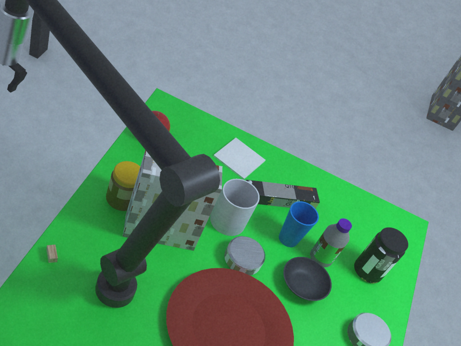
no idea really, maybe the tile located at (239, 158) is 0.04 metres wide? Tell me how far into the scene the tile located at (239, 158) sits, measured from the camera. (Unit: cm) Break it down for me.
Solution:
Actual size ~ 9.6 cm
Edge pixels: (224, 146), (254, 170)
Apparent size = sqrt((254 - 224)**2 + (170 - 146)**2) = 38 px
Focal length ~ 660 px
Depth = focal length * actual size / apparent size = 660 * 9.6 / 38 = 166.7 cm
